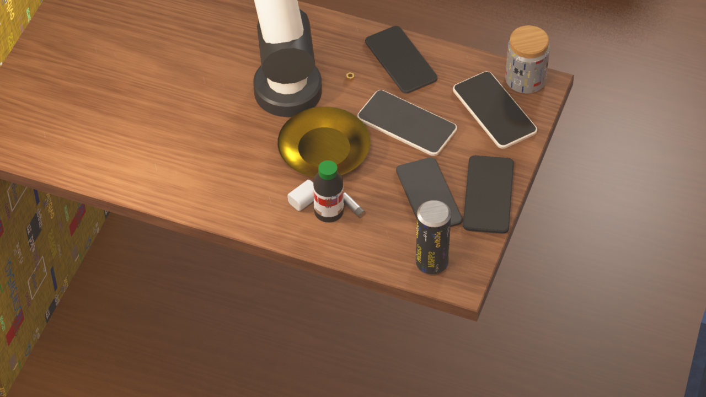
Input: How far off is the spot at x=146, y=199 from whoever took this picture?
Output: I'd say 3.33 m.
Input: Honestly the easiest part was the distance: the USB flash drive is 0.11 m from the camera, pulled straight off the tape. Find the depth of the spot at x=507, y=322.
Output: Its depth is about 4.09 m.
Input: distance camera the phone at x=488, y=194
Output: The camera is 3.33 m from the phone at x=488, y=194.
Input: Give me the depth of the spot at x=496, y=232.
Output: Maybe 3.28 m.
